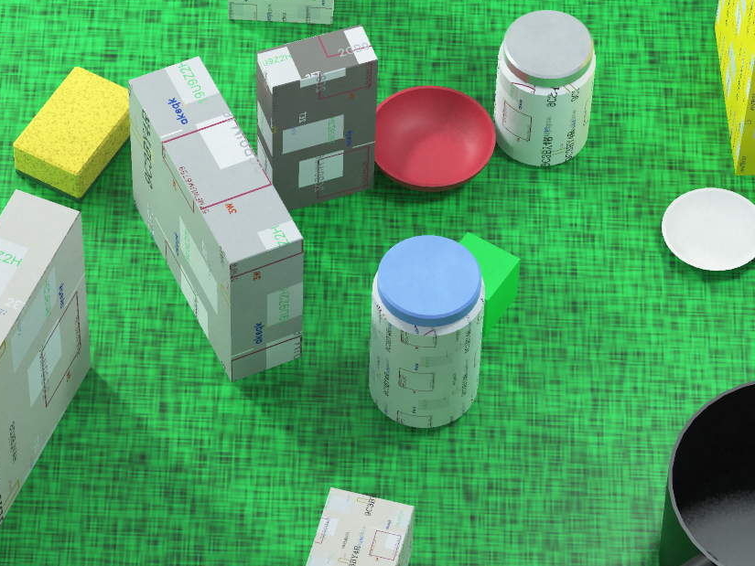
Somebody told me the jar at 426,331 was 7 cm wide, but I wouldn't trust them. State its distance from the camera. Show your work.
Physical size ≈ 8.7 cm
Edge pixels: (370, 329), (481, 333)
Size in the image = √((481 − 370)² + (333 − 329)²) = 111 px
Focal length ≈ 3790 px
Distance from the camera = focal length × physical size / size in the image = 3790 × 8.7 / 111 = 297.1 cm
